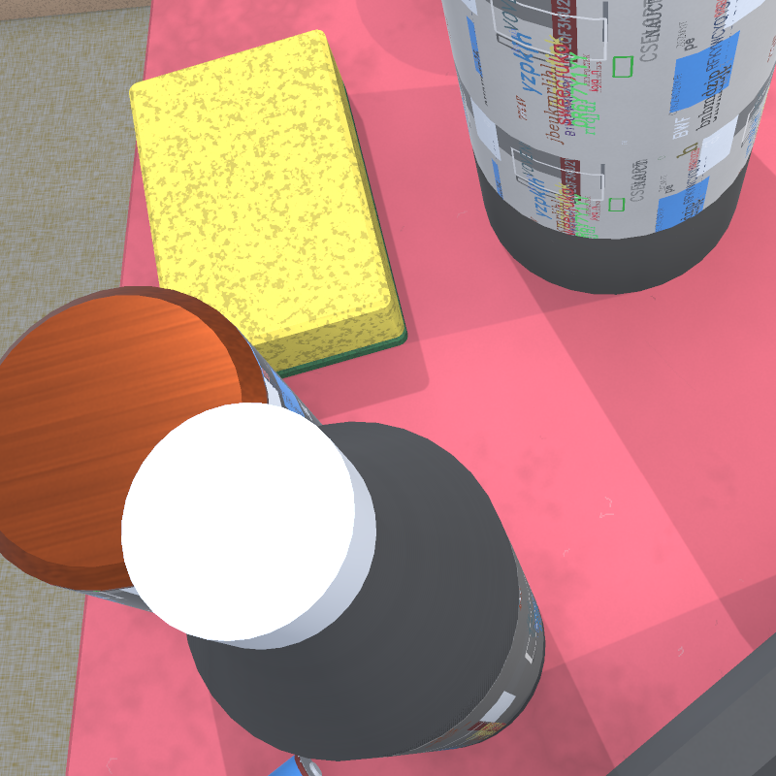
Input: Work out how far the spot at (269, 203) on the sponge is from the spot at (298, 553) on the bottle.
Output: About 21.7 cm apart.
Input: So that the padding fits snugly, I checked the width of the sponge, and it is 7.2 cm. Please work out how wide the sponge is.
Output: 7.2 cm
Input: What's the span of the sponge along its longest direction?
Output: 11.1 cm end to end.
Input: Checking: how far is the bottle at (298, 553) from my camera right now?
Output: The depth is 12.1 cm.
